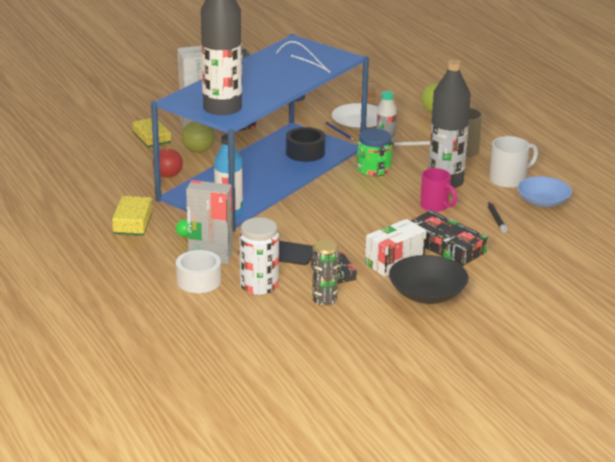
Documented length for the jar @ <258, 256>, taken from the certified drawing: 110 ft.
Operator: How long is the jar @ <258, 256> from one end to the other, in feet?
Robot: I think there's been a mix-up: it looks like 0.5 ft, not 110 ft.
